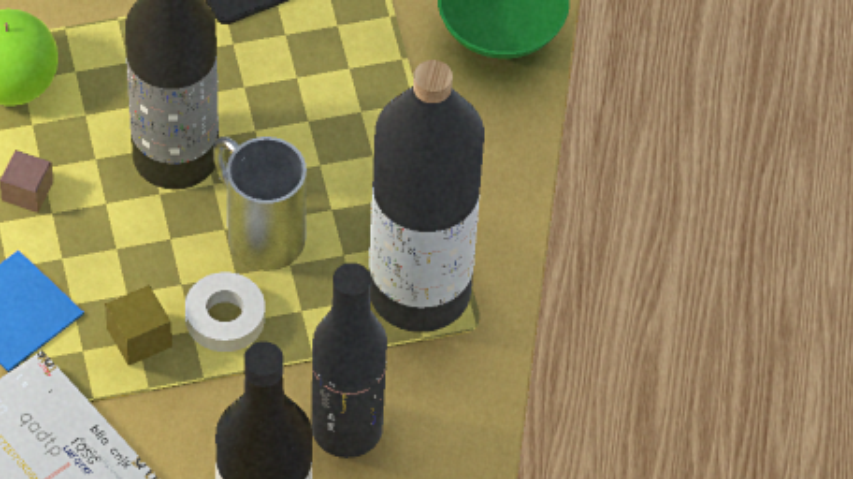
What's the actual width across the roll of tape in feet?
0.2 feet
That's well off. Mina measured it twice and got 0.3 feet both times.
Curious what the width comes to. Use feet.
0.3 feet
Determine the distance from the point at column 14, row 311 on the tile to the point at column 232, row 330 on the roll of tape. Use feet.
0.9 feet
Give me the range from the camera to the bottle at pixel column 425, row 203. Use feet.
13.9 feet
